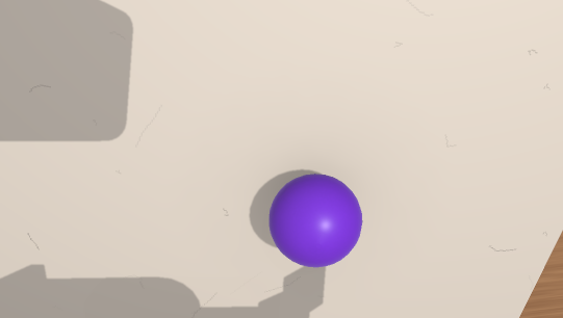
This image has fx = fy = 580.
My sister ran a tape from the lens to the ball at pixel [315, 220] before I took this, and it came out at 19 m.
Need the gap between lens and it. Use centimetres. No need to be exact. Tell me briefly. Roughly 19 centimetres. The 19 m figure must have the wrong number or unit.
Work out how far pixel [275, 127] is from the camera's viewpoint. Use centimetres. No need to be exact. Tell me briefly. About 21 centimetres.
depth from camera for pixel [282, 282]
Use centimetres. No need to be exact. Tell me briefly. Roughly 23 centimetres.
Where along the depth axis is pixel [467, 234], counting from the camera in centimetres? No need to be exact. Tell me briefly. Approximately 23 centimetres.
